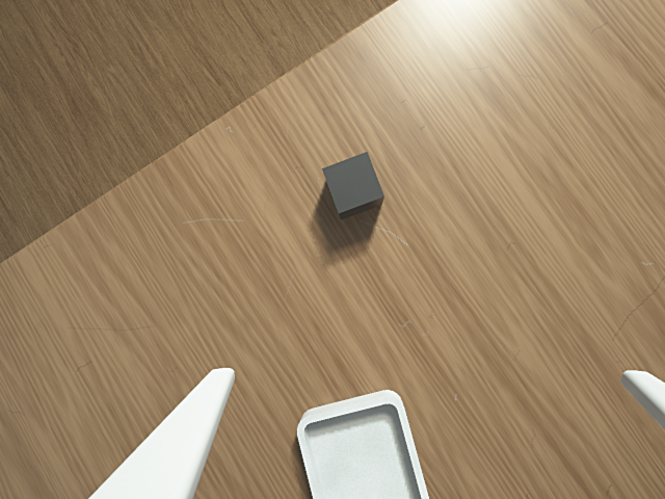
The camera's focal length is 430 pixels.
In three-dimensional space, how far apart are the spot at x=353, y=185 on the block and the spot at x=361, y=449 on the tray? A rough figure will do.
0.14 meters

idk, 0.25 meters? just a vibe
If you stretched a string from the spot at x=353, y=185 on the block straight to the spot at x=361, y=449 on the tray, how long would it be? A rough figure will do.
0.14 meters

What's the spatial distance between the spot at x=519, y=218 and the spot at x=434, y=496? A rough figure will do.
0.15 meters

